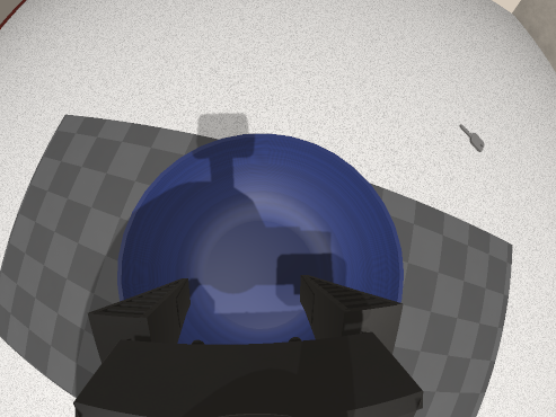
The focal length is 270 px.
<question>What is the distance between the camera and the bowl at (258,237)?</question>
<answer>18.5 centimeters</answer>
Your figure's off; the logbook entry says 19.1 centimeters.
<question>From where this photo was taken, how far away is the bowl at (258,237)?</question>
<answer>19.1 centimeters</answer>
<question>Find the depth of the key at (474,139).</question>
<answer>24.6 centimeters</answer>
